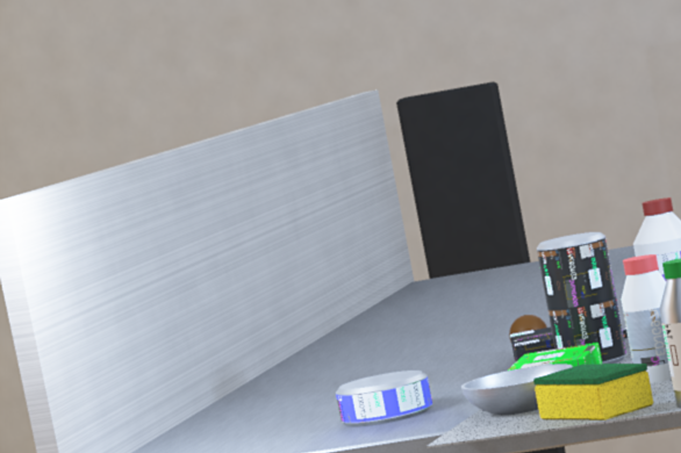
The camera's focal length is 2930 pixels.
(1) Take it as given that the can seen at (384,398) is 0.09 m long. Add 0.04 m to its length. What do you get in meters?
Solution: 0.13 m
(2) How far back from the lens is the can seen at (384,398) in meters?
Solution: ~2.83 m
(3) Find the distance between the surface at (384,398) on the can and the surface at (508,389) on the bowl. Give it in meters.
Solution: ~0.18 m
